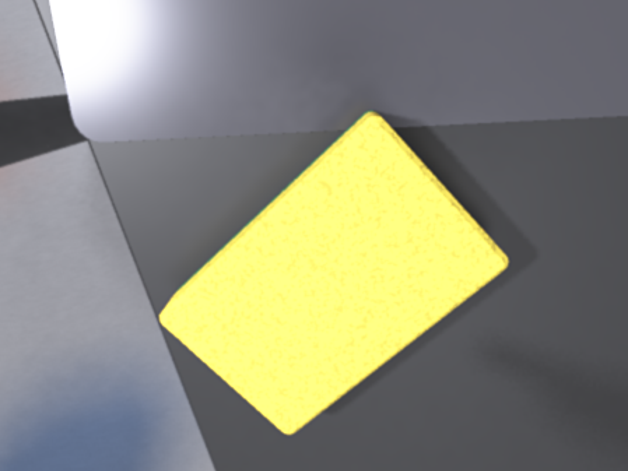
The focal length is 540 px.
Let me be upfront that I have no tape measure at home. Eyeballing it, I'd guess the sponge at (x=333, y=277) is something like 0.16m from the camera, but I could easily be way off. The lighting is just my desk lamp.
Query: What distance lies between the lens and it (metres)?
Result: About 0.193m from the camera.
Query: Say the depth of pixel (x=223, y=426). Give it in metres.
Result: Roughly 0.246m from the viewpoint.
